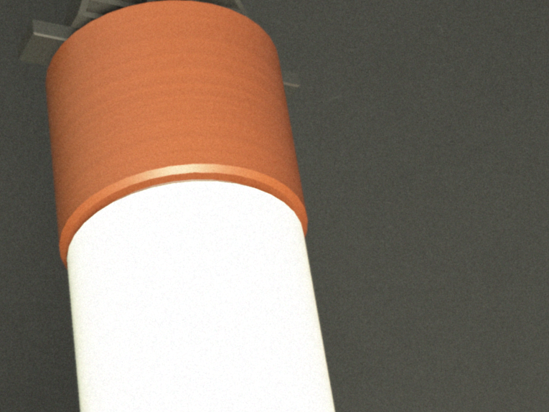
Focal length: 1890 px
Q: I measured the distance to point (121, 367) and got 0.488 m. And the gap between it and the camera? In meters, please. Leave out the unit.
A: 0.488
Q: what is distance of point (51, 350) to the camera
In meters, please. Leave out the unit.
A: 1.661
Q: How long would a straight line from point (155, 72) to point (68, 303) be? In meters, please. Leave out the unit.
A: 1.174
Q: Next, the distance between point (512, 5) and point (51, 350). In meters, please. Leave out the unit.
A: 0.589
